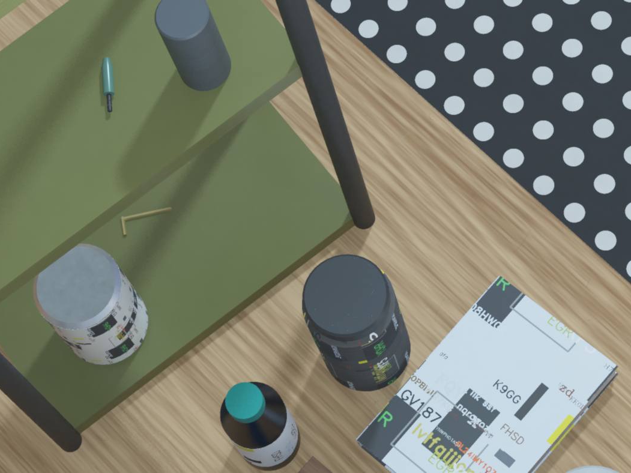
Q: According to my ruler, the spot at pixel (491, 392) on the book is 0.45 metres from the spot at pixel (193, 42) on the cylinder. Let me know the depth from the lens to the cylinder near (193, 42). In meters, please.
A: 1.39 metres
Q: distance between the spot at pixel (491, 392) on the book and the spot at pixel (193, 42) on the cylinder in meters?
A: 0.45 metres
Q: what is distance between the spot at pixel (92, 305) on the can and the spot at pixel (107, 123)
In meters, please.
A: 0.22 metres
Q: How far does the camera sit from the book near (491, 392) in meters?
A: 1.68 metres
